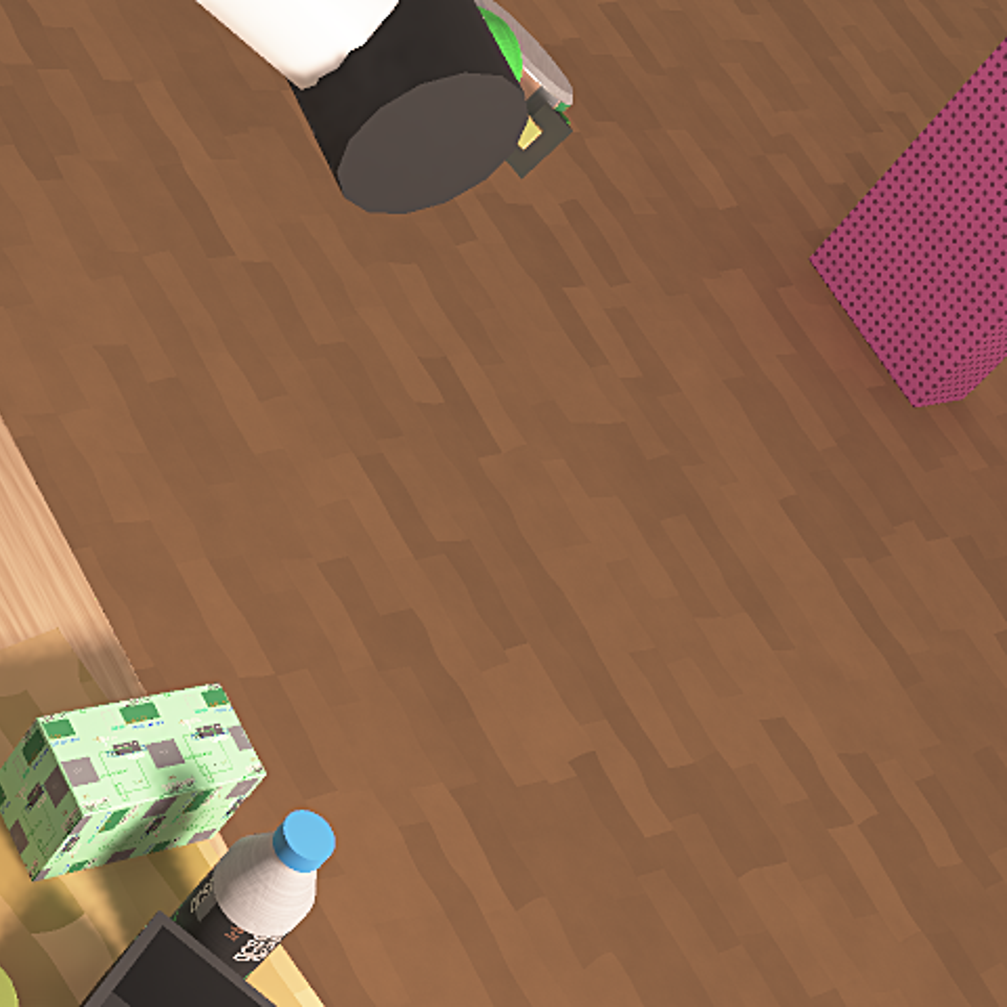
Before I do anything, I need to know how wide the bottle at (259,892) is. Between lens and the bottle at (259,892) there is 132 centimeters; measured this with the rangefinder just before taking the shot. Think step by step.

Distance = 132.0 cm, as given
Endpoints: (228, 852), (302, 918)
Apparent span = √((302 − 228)² + (918 − 852)²) = 99 px
Focal length ≈ 2500 px
Real span = distance × apparent span / focal length = 132.0 × 99 / 2500 = 5.2 cm
